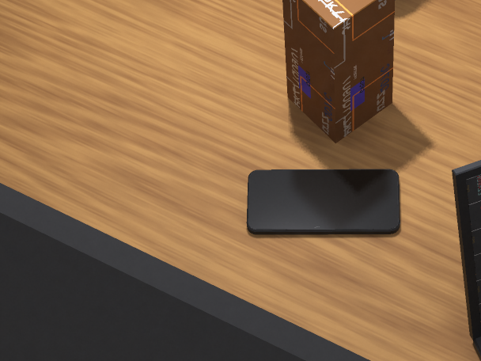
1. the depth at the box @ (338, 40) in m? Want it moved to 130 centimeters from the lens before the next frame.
approx. 1.75 m
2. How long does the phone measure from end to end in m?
approx. 0.14 m
